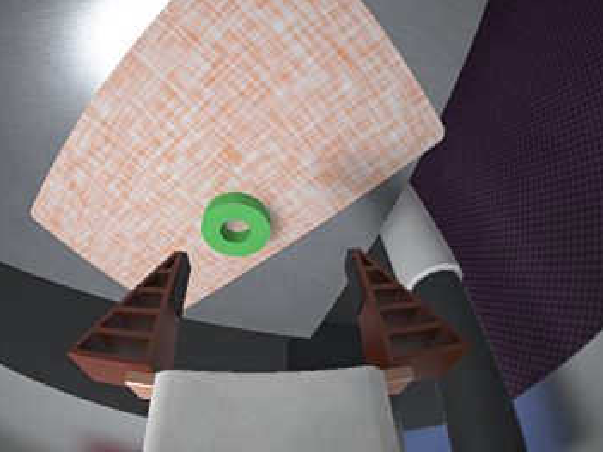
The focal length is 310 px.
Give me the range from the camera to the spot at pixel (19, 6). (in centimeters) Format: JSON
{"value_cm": 15}
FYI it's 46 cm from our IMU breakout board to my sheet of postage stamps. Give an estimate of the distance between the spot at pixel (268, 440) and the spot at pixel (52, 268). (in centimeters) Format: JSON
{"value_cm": 48}
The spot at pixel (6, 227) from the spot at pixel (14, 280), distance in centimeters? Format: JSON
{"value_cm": 213}
